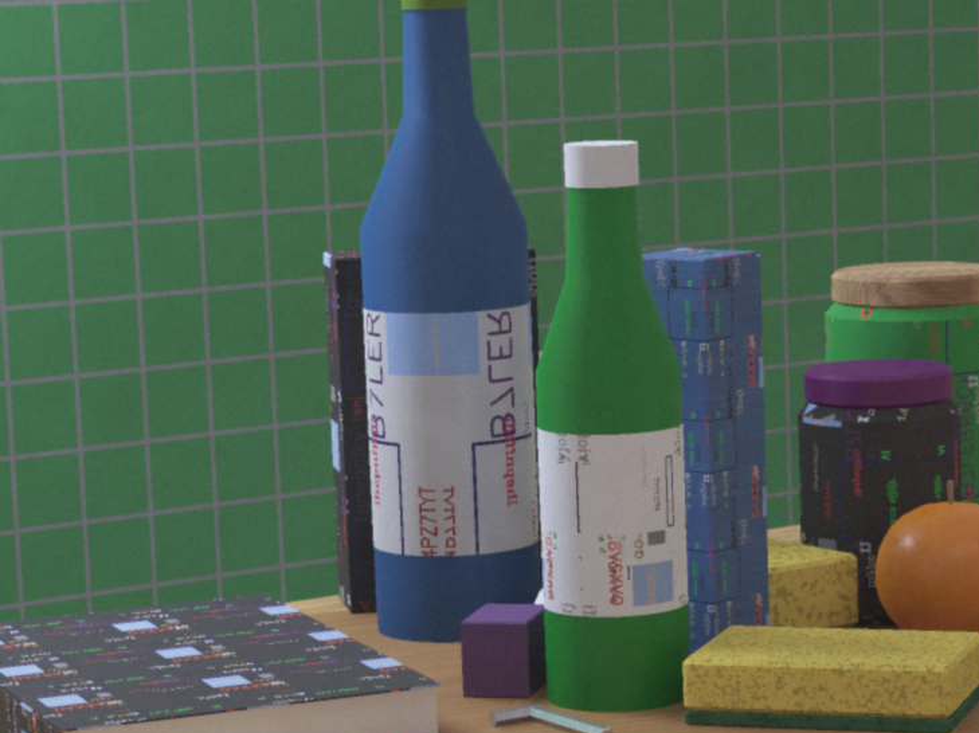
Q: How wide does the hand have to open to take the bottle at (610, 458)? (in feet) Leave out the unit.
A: 0.2
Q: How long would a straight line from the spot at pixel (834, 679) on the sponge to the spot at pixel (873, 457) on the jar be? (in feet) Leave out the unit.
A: 0.7
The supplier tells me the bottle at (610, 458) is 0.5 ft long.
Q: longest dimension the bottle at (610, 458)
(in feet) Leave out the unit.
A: 0.5
